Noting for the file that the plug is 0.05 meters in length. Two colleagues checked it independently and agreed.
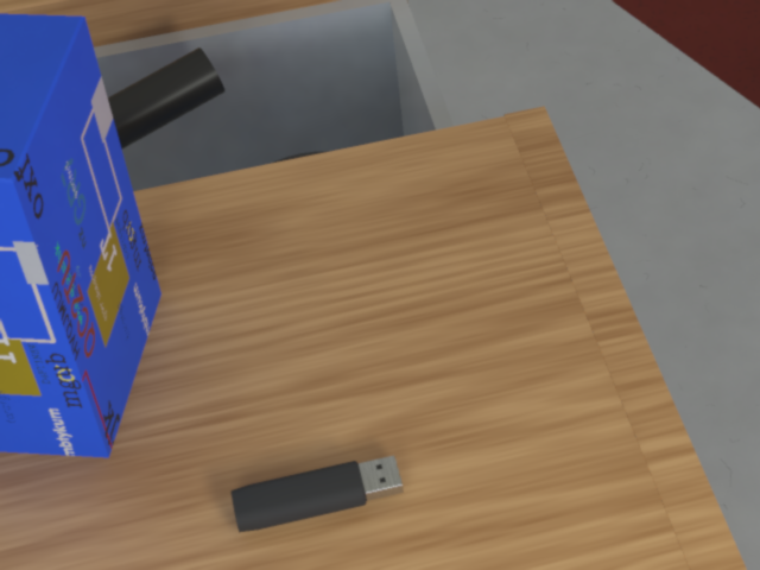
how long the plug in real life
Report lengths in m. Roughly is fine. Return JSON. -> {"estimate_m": 0.05}
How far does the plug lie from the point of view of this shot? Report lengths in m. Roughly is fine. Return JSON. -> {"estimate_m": 0.49}
